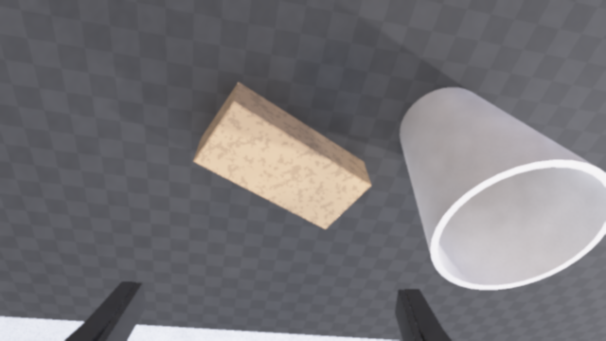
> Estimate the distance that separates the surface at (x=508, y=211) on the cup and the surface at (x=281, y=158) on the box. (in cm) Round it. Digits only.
13
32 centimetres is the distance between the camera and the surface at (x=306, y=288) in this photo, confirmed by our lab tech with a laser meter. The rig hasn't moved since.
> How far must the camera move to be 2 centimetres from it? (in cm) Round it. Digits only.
30
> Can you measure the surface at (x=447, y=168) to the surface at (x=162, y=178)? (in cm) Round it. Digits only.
18
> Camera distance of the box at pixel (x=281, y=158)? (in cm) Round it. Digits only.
21
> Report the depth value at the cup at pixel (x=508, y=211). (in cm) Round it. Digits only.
20
